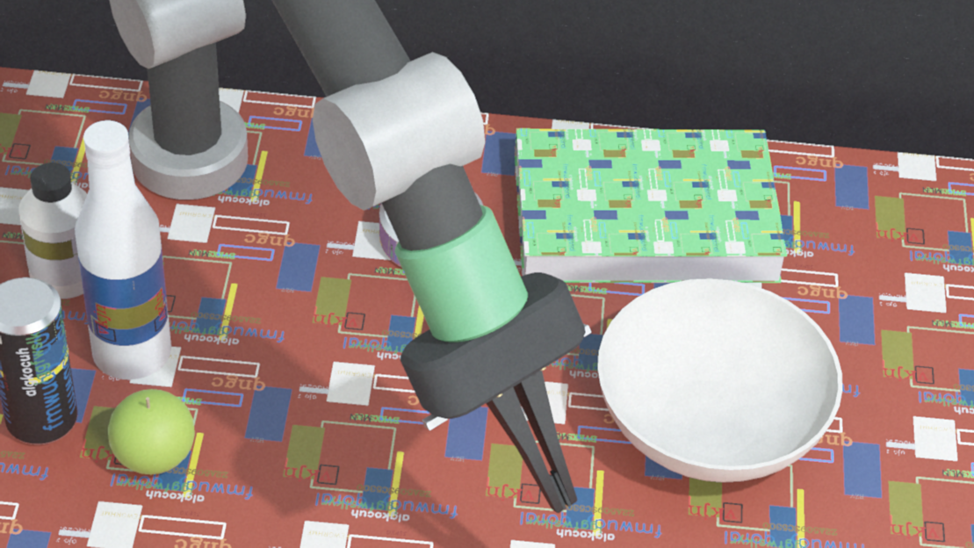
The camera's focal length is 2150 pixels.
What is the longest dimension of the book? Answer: 0.21 m.
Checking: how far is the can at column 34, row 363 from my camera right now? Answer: 1.52 m.
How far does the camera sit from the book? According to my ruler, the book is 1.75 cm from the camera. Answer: Roughly 1.75 m. The 1.75 cm figure must have the wrong number or unit.
